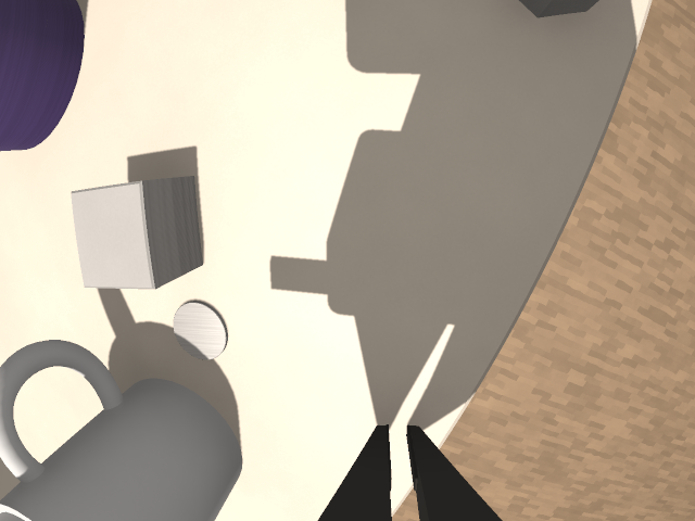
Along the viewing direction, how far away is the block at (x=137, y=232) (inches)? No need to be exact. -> Looks like 4in.
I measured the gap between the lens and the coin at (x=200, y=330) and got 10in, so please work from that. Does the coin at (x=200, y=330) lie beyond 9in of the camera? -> yep
